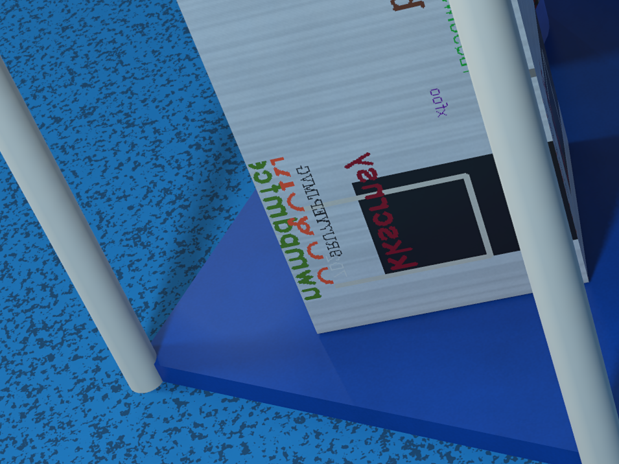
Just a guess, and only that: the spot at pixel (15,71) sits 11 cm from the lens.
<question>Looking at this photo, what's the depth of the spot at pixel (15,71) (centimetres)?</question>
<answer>66</answer>
